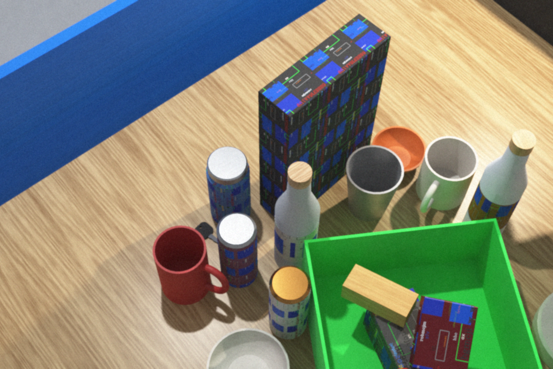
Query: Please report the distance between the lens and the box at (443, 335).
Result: Roughly 100cm.
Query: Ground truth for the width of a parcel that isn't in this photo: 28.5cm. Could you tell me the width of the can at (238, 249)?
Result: Roughly 5.1cm.
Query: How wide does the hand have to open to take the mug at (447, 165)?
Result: That'd be about 7.4cm.
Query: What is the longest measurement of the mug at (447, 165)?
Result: 11.1cm.
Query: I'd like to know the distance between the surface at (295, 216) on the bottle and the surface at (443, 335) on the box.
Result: I'd say 23.5cm.
